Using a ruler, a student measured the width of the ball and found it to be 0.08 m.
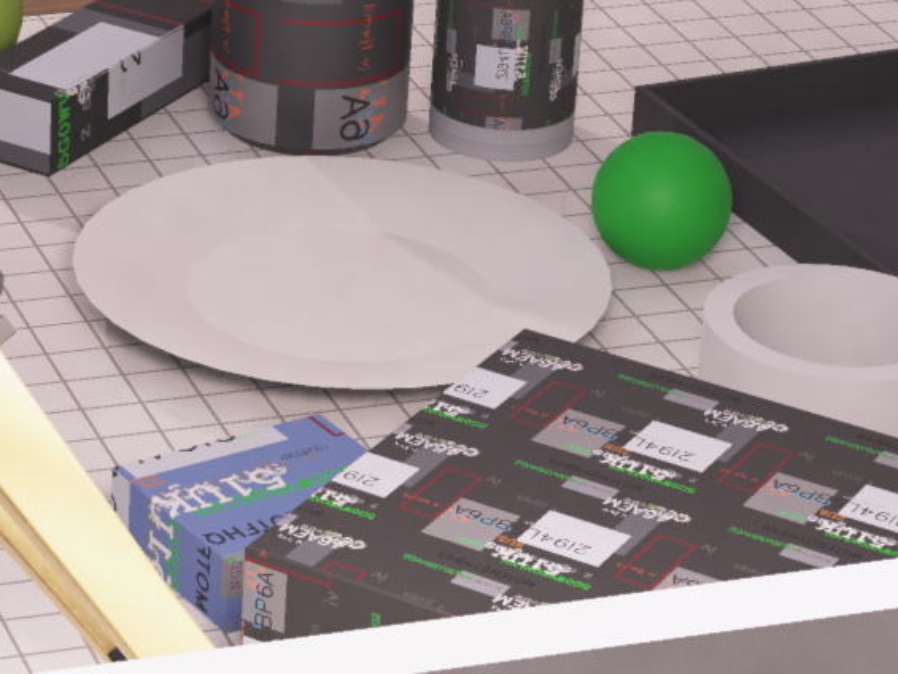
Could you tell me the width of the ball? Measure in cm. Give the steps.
Actual size = 8.0 cm (as stated)
So the width is 8.0 cm.
